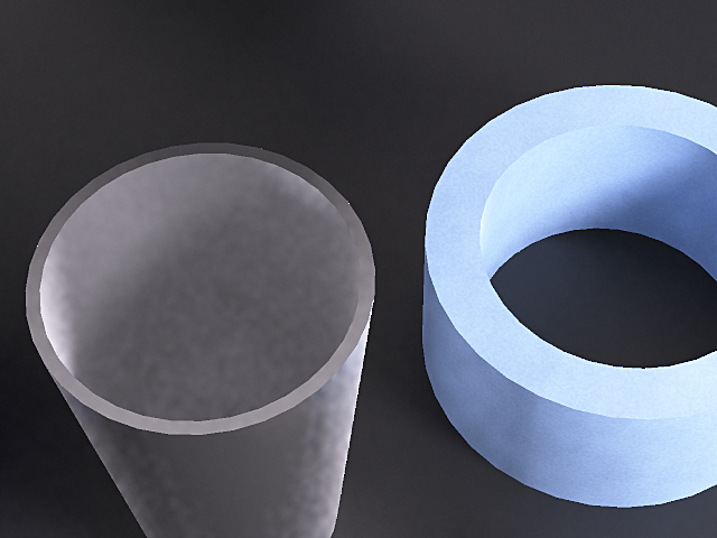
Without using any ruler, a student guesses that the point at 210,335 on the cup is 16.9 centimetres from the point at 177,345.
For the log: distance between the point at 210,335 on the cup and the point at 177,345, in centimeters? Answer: 0.9
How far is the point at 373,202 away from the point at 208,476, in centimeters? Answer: 16.1
